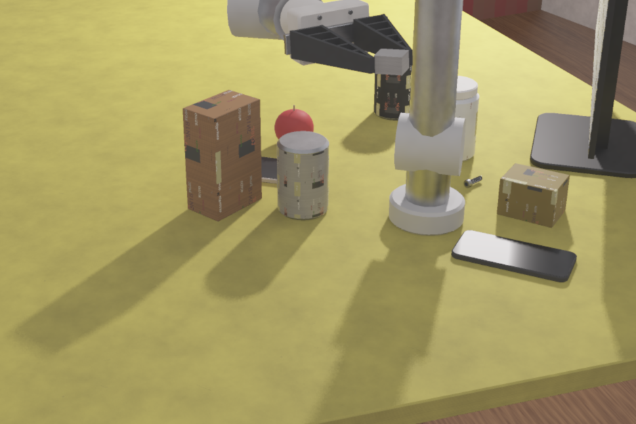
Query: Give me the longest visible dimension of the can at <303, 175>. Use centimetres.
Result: 12
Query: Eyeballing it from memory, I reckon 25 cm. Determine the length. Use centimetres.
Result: 12
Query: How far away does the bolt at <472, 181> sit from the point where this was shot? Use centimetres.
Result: 148
